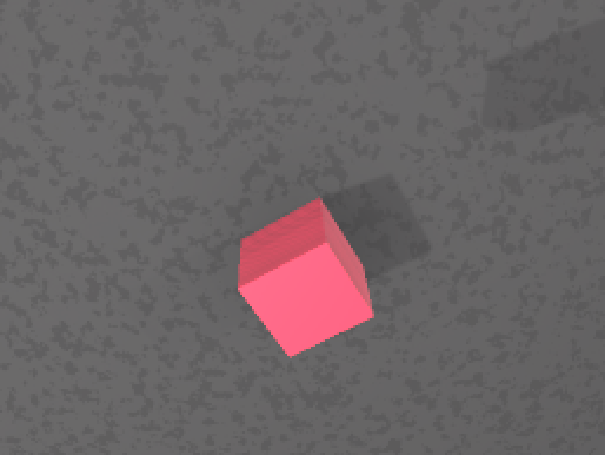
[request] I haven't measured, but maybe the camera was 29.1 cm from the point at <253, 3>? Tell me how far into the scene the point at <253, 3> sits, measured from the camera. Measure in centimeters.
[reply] 21
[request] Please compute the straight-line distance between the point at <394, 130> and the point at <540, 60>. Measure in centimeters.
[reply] 5.6
